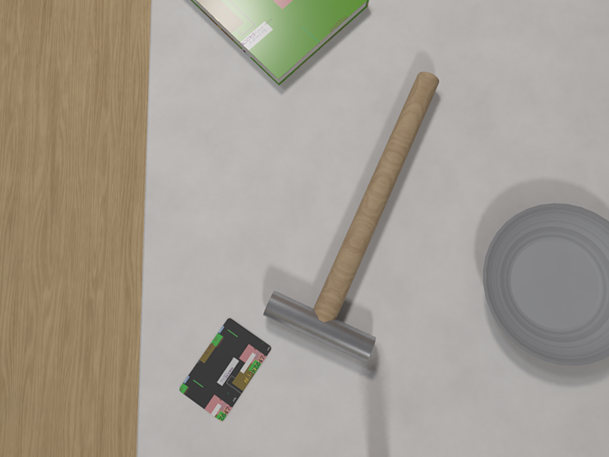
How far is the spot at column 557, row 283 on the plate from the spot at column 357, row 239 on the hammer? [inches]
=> Just about 8 inches.
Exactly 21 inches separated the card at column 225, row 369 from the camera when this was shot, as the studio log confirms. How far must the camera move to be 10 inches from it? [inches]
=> Going by the figure you gave, it's 11 inches.
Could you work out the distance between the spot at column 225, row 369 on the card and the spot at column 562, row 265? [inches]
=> 14 inches
